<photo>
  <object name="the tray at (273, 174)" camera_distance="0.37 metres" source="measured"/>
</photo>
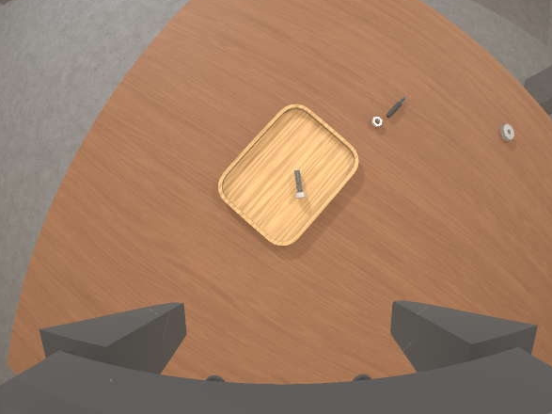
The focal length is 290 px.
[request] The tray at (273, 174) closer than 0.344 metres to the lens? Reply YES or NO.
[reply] NO
